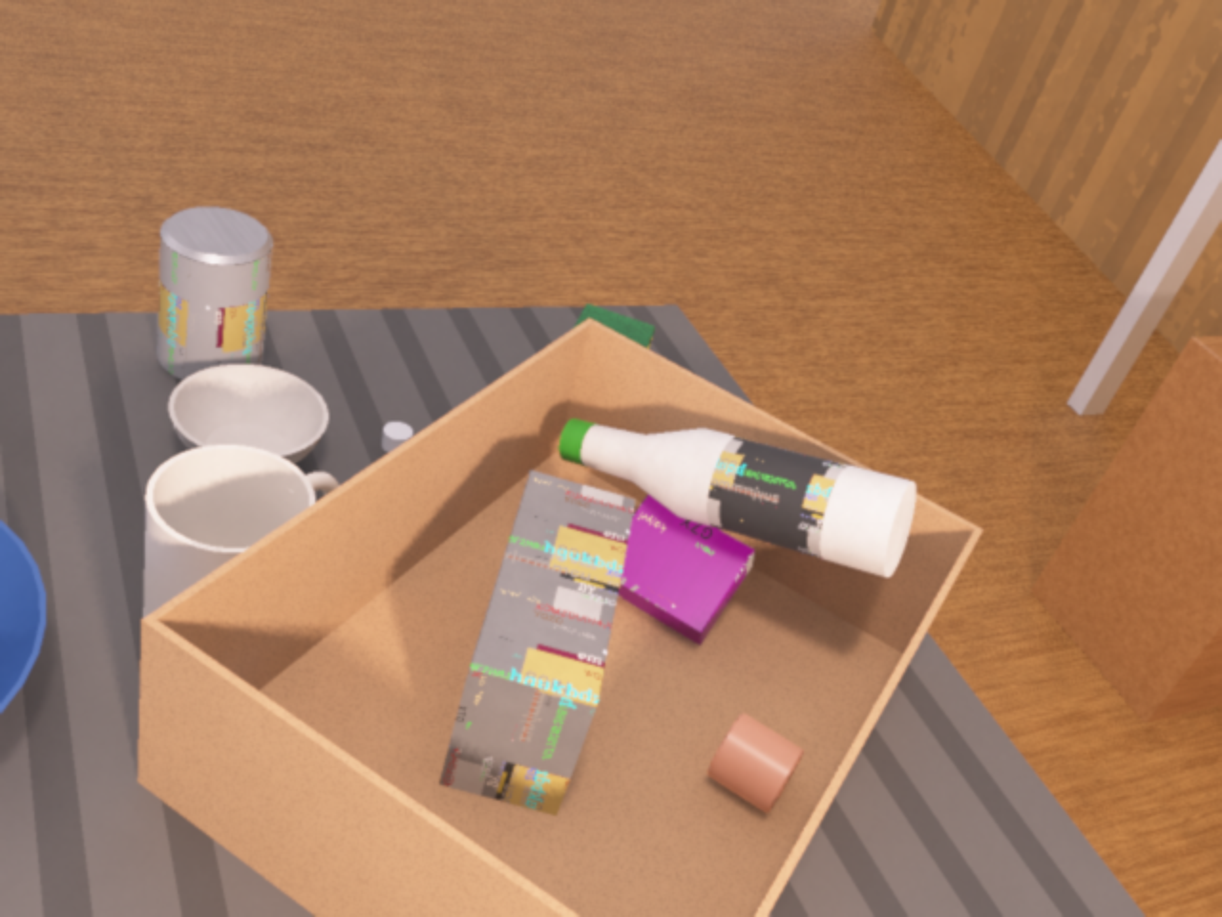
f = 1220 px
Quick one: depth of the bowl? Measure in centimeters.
Relative to the camera, the bowl sits at a depth of 86.1 centimeters.

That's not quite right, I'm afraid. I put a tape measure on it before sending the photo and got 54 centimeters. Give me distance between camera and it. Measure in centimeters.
The bowl sits 54 centimeters from the camera.

